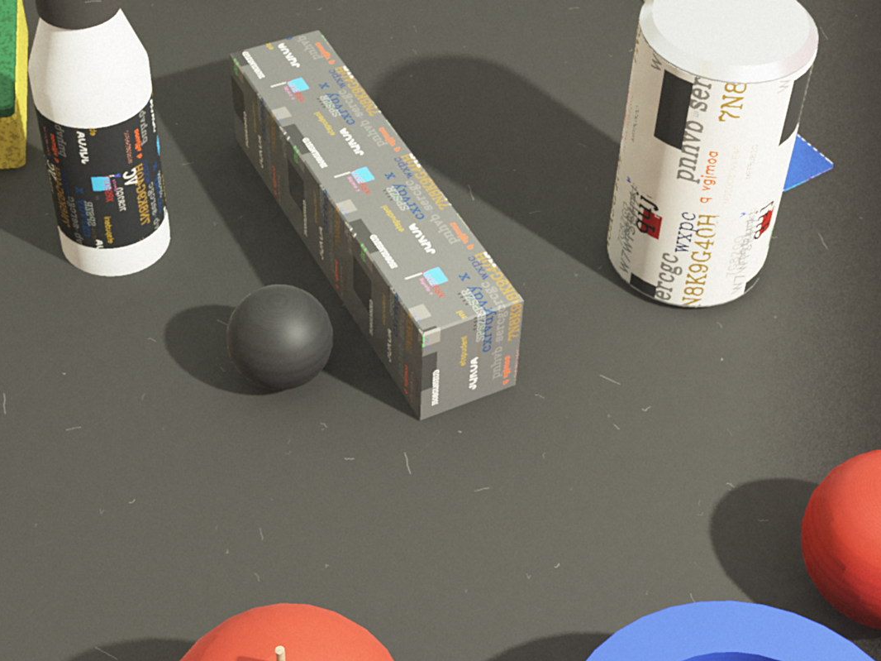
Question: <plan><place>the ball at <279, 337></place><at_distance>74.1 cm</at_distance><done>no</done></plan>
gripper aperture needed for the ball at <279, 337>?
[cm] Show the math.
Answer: Depth ≈ 59.3 cm
Opposite edges: (226, 337), (331, 337)
Span in the image = 331 − 226 = 105 px
Focal length ≈ 1600 px
Physical span = depth × span in the image ÷ focal length = 59.3 × 105 ÷ 1600 = 3.9 cm
